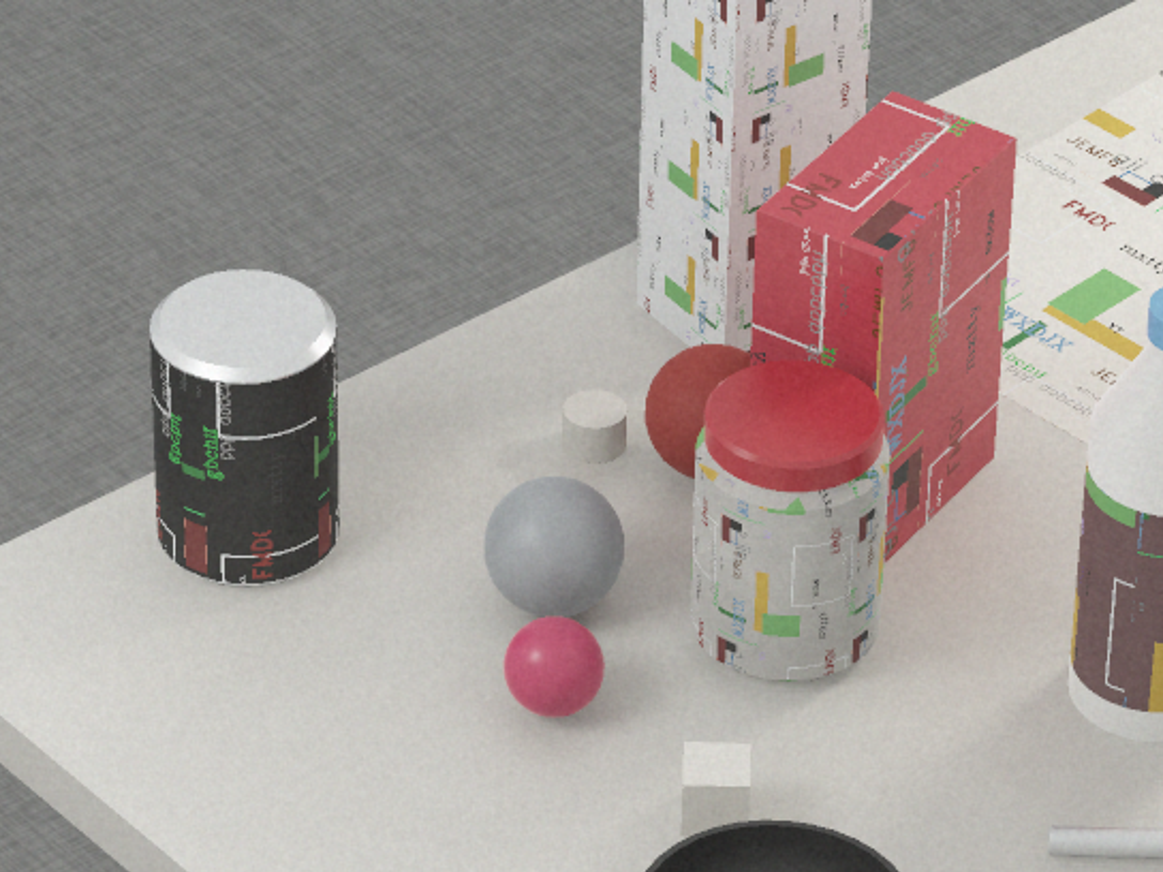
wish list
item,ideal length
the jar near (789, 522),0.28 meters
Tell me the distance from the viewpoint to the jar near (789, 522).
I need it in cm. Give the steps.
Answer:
Physical size ≈ 12.6 cm
Edge pixels: (784, 681), (795, 363)
Size in pixels = √((795 - 784)² + (681 - 363)²) = 318 px
Focal length ≈ 6240 px
Depth = focal length × physical size / size in pixels = 6240 × 12.6 / 318 = 247.2 cm
